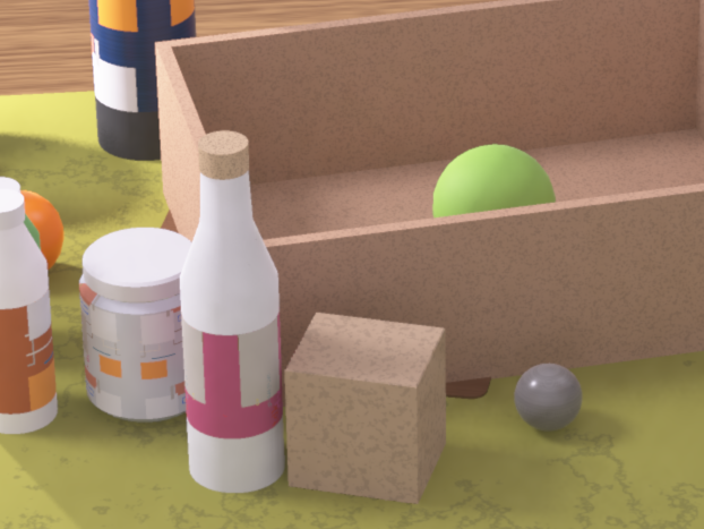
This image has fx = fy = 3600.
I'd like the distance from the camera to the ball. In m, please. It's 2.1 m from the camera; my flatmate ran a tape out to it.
2.1 m

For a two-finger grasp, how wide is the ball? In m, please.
0.04 m

